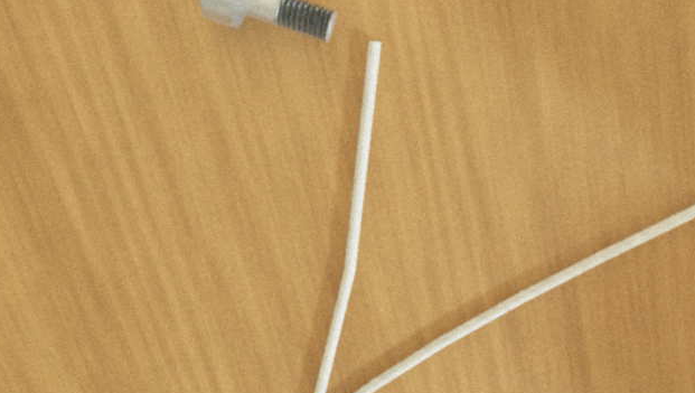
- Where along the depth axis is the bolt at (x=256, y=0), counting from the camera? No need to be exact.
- Roughly 5 inches
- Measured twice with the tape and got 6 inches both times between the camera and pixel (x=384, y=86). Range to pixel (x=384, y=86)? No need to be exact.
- 6 inches
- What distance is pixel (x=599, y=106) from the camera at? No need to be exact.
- Roughly 6 inches
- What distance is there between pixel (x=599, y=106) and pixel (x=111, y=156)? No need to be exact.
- Roughly 5 inches
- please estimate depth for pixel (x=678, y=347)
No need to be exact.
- Roughly 7 inches
